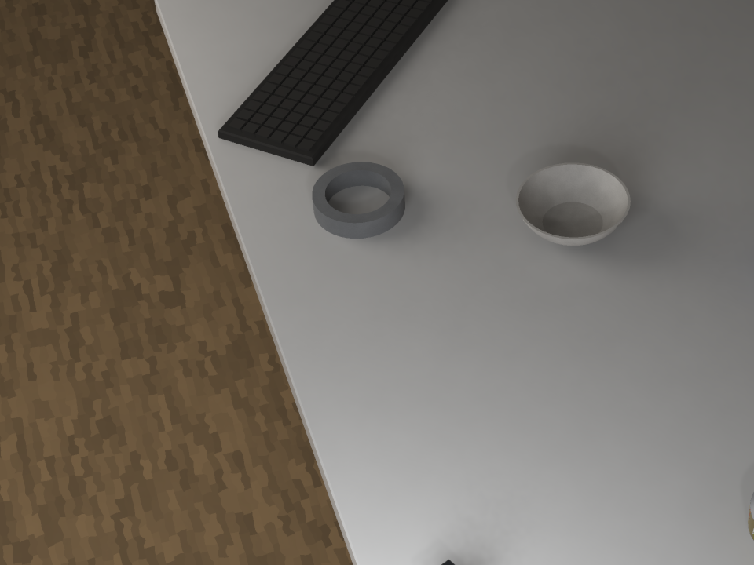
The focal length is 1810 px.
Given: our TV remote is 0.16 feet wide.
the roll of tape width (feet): 0.3
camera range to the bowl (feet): 6.8
